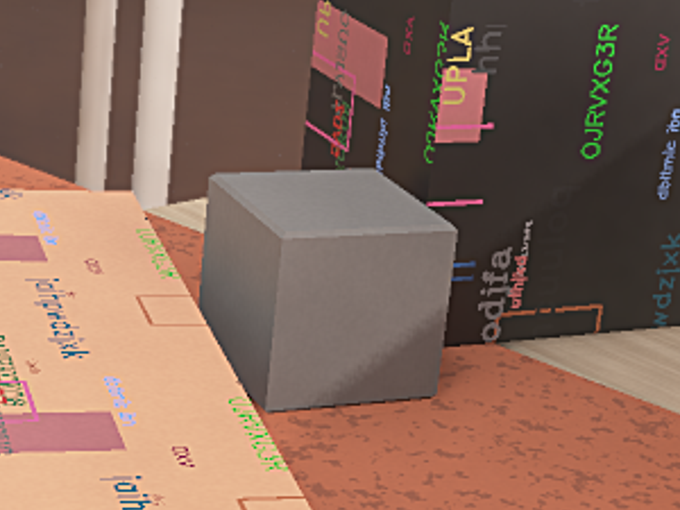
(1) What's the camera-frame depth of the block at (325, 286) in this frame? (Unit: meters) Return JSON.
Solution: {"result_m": 0.267}
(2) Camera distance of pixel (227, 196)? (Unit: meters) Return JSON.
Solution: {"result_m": 0.277}
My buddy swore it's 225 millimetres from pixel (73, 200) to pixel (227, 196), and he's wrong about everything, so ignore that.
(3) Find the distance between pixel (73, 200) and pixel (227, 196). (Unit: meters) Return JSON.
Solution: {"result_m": 0.034}
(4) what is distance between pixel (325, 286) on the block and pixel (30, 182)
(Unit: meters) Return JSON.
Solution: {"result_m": 0.096}
